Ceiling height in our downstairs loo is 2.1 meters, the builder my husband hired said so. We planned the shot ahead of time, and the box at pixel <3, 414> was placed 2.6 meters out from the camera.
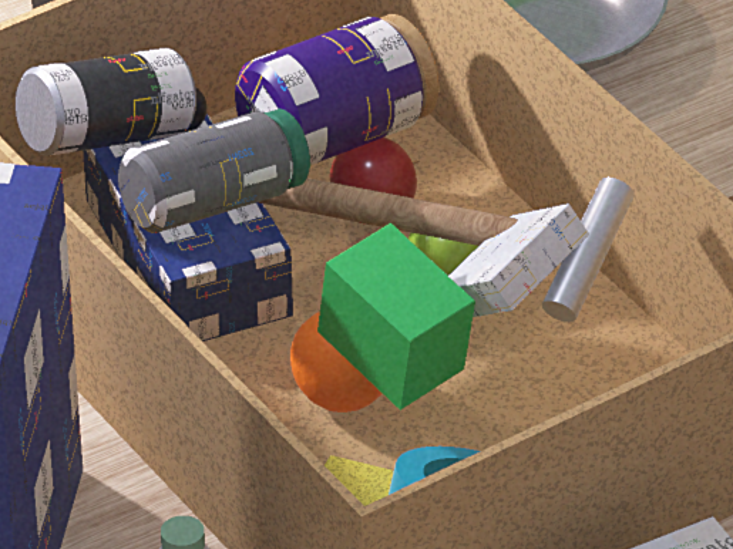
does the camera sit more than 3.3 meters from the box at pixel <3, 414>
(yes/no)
no
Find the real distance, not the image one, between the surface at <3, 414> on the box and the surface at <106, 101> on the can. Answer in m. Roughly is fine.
0.3 meters
